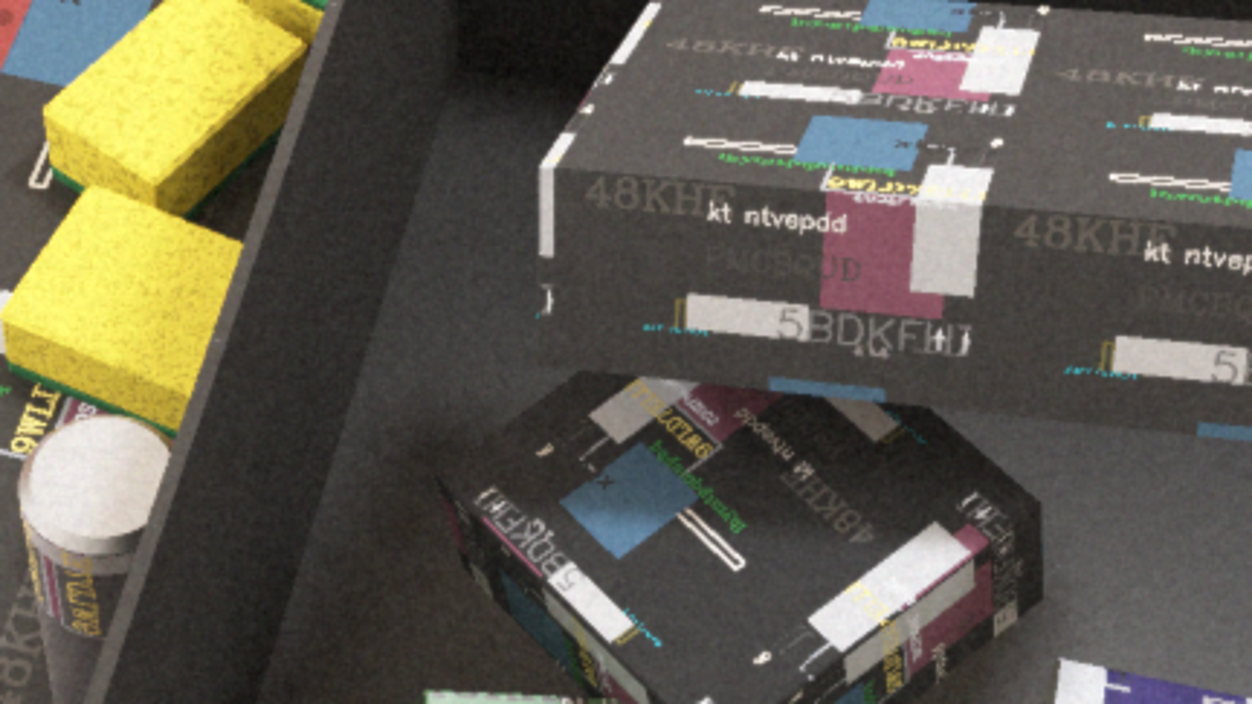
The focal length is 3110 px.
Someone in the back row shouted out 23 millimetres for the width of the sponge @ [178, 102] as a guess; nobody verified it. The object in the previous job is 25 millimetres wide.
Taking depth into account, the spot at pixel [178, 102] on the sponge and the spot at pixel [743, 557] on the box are 380 millimetres apart.
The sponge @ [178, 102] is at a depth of 1169 millimetres.
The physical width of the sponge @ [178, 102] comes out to 93 millimetres.
